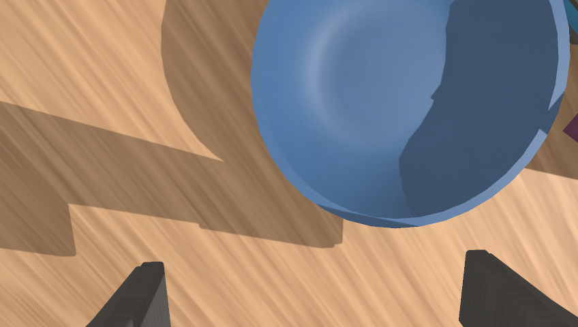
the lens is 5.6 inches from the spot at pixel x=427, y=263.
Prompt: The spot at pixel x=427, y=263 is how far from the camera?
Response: 5.6 inches.

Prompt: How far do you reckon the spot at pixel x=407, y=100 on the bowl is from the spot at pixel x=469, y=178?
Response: ~1.2 inches.

